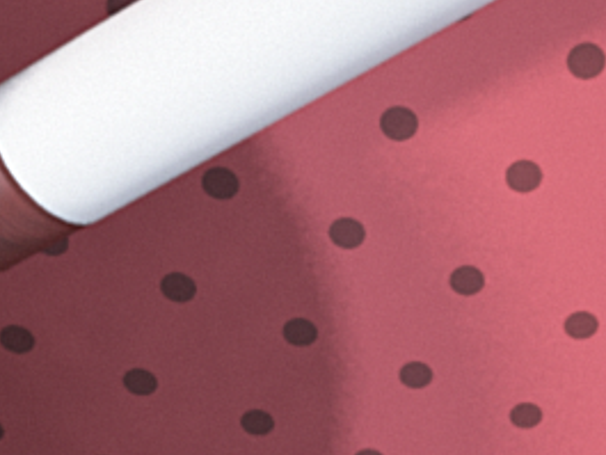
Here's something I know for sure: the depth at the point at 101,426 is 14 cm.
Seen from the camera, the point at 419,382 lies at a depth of 13.1 cm.
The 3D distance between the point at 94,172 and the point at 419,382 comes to 4.7 cm.
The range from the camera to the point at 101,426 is 14 cm.
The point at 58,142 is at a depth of 10.4 cm.
